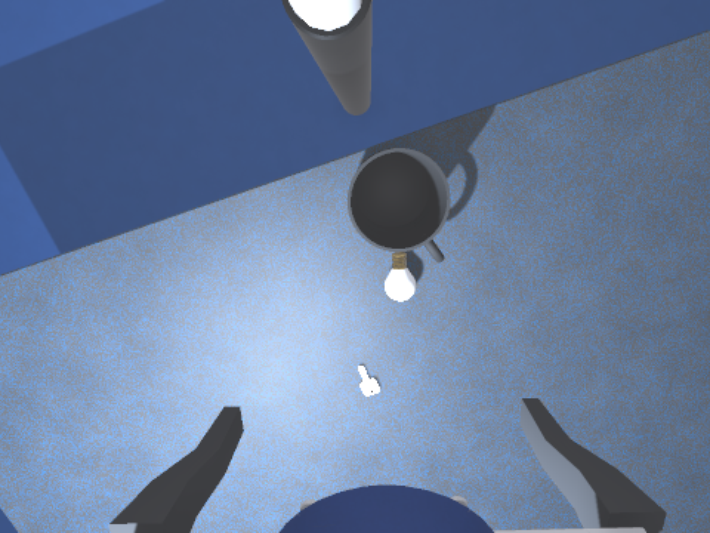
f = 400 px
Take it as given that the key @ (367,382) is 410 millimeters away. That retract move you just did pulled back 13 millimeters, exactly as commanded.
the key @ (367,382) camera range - 410 millimeters.
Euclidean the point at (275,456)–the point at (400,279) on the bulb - 252 millimeters.
